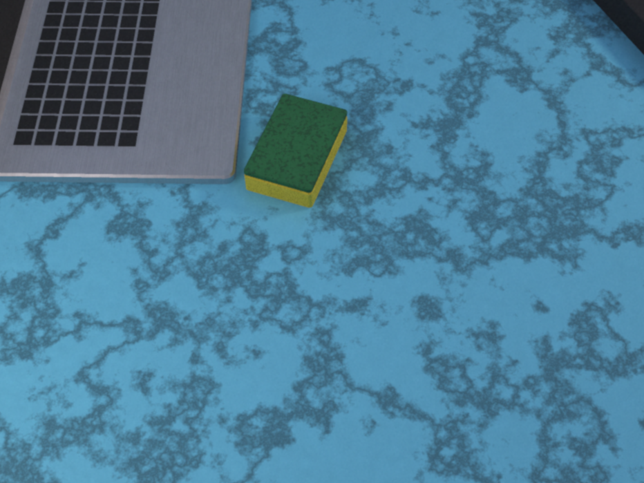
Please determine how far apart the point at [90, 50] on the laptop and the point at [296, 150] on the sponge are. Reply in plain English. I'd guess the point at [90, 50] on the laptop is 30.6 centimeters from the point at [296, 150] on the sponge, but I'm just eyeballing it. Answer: Measured point to point, the point at [90, 50] on the laptop and the point at [296, 150] on the sponge are 24.7 centimeters apart.
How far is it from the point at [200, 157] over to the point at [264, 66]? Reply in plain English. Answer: A straight line from the point at [200, 157] to the point at [264, 66] would be 13.5 centimeters long.
